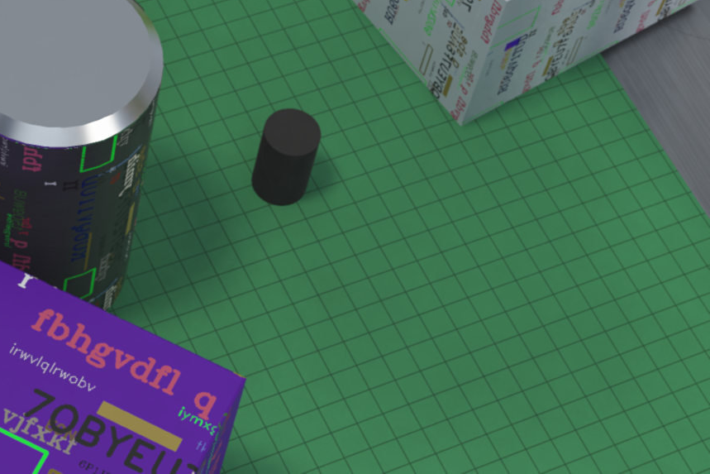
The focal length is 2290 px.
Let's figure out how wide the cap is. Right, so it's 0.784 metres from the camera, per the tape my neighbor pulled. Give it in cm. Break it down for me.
Distance = 78.4 cm (your figure)
Edges: (259, 149), (312, 164)
Apparent size = √((312 − 259)² + (164 − 149)²) = 55 px
Physical size = distance × apparent size / focal length = 78.4 × 55 / 2290 = 1.9 cm
